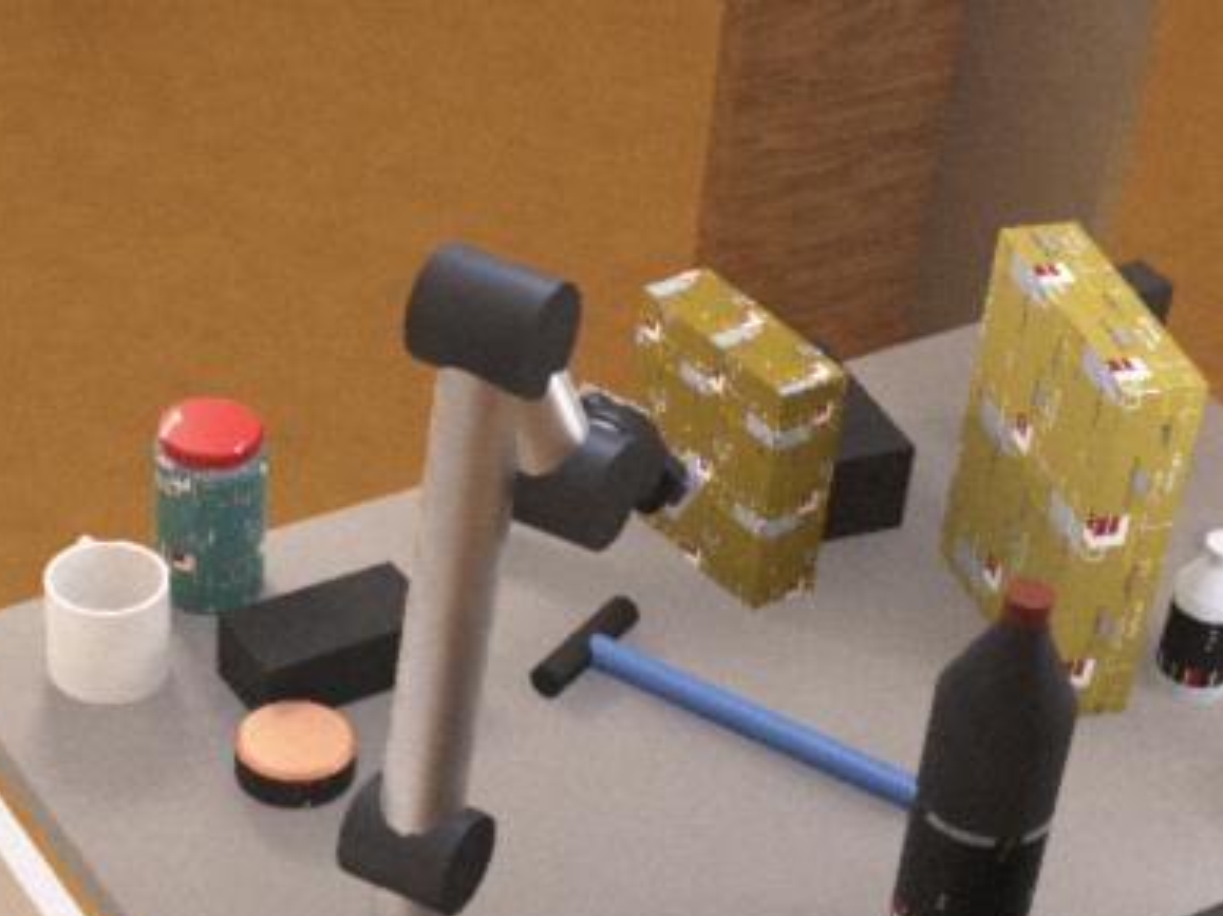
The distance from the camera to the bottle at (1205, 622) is 2.14 m.
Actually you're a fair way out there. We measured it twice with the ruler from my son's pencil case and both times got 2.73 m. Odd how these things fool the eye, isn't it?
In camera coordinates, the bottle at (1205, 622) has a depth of 2.73 m.
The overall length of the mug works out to 0.15 m.
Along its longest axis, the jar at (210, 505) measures 0.2 m.
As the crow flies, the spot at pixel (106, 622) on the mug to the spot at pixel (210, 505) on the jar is 0.16 m.
